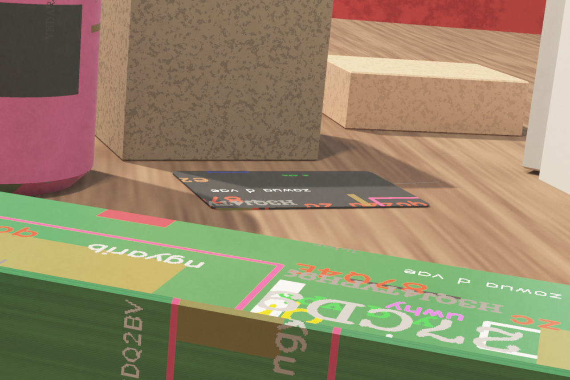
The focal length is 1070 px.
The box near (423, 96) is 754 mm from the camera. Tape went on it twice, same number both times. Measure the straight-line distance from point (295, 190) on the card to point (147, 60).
I get 109 mm.
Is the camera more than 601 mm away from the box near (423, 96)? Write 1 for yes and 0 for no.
1
